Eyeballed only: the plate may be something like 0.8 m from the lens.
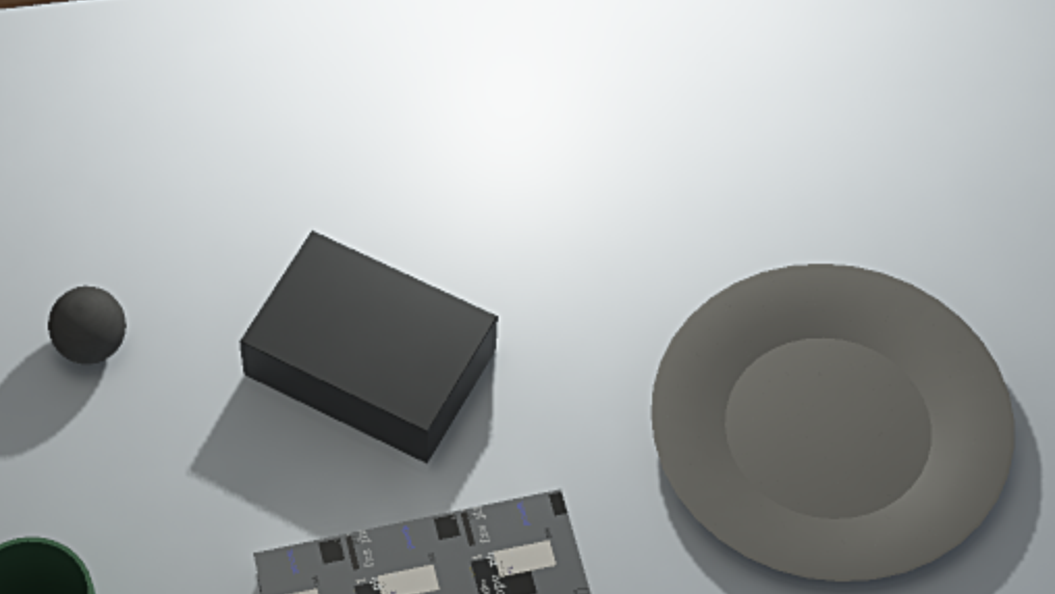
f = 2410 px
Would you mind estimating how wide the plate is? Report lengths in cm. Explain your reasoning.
Depth ~ 148.9 cm
Edge pixels: (653, 422), (1012, 422)
Span in pixels = 1012 - 653 = 359 px
Physical span = depth * span in pixels / focal length = 148.9 * 359 / 2410 = 22.2 cm
